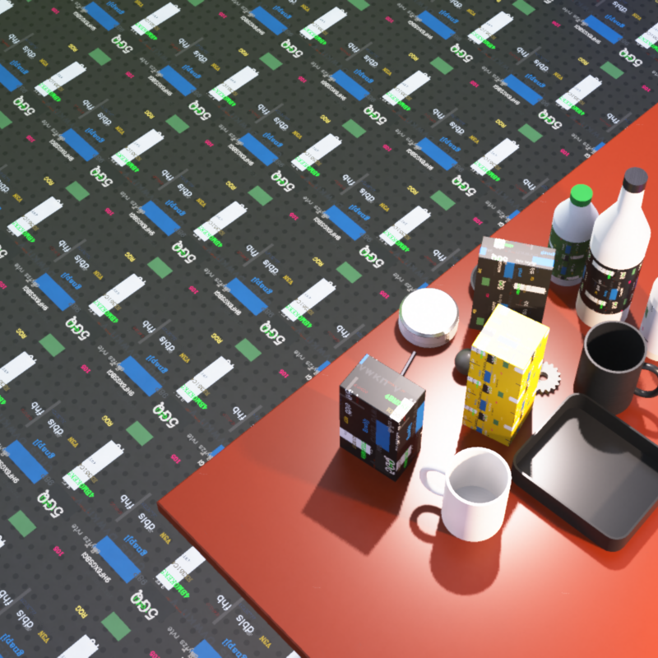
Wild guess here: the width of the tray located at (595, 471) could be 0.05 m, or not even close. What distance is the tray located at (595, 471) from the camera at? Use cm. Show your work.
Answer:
True size ≈ 18.7 cm
Edge pixels: (538, 429), (651, 512)
Size in the image = √((651 − 538)² + (512 − 429)²) = 140 px
Focal length ≈ 1460 px
Depth = focal length × true size / size in the image = 1460 × 18.7 / 140 = 195.0 cm
